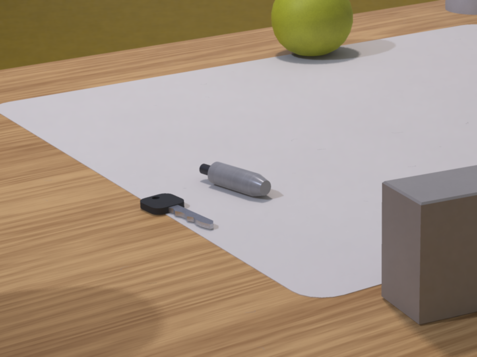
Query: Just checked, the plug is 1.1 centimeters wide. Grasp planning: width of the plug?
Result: 1.1 centimeters
